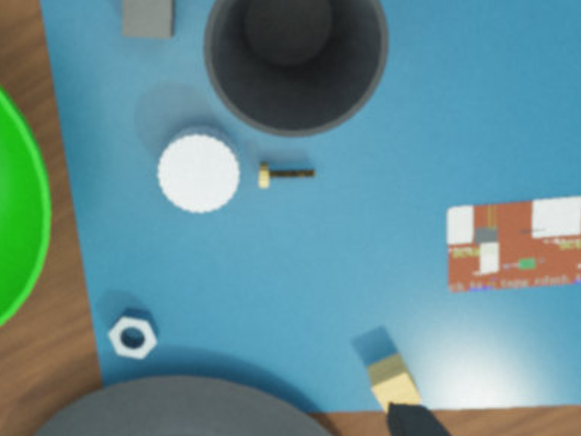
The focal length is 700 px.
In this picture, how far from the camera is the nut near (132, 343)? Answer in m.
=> 0.433 m
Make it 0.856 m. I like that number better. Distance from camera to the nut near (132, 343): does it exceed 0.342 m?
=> Yes
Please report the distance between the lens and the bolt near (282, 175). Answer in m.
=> 0.392 m
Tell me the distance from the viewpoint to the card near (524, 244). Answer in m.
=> 0.422 m
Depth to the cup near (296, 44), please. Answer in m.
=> 0.371 m
